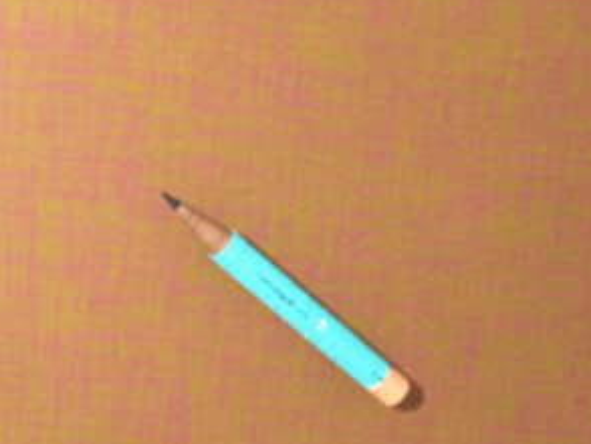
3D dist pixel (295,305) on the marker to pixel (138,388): 63mm
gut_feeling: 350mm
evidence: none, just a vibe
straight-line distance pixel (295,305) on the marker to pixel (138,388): 63mm
